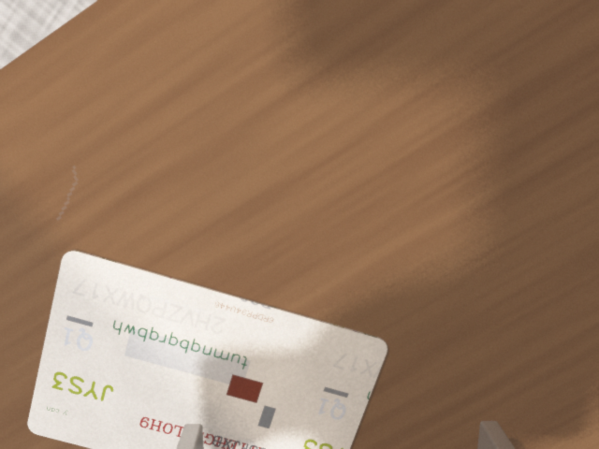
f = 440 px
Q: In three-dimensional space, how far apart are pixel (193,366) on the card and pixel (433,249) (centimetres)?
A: 6.9 centimetres
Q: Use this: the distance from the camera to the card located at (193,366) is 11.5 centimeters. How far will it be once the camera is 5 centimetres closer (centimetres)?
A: 6.5 centimetres
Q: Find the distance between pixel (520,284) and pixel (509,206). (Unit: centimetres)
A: 2.1 centimetres
